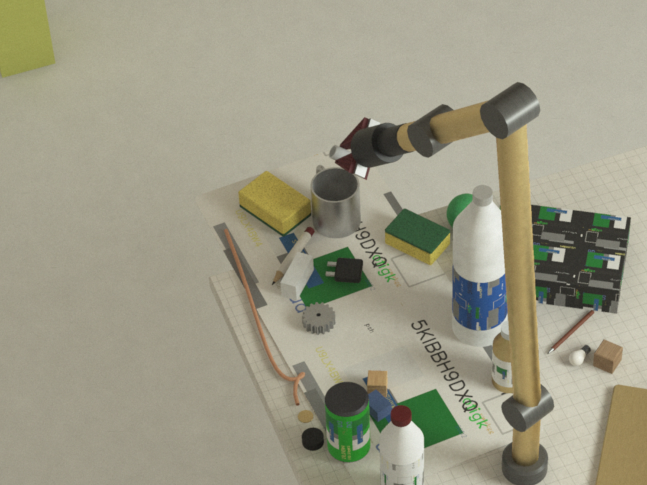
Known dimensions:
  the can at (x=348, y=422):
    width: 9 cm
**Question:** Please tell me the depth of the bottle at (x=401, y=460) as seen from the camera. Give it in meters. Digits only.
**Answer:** 4.43

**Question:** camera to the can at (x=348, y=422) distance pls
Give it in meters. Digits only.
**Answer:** 4.54

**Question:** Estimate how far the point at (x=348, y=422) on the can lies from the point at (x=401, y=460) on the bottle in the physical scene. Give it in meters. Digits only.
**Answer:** 0.17

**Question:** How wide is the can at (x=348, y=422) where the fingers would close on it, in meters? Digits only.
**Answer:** 0.09

